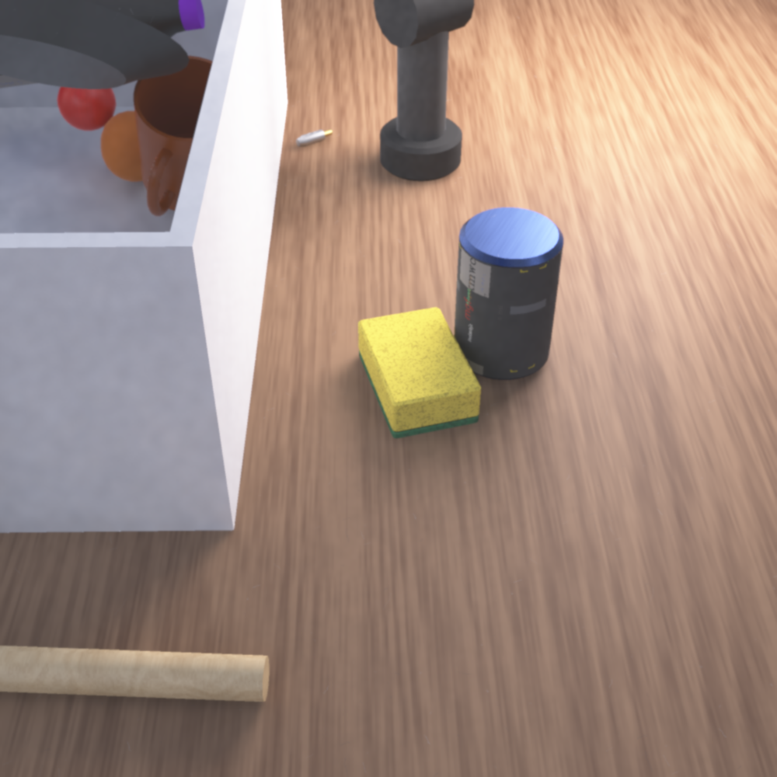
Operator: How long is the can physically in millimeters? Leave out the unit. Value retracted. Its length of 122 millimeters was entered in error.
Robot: 126
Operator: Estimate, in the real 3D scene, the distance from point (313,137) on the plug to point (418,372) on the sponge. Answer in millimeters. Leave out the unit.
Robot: 402
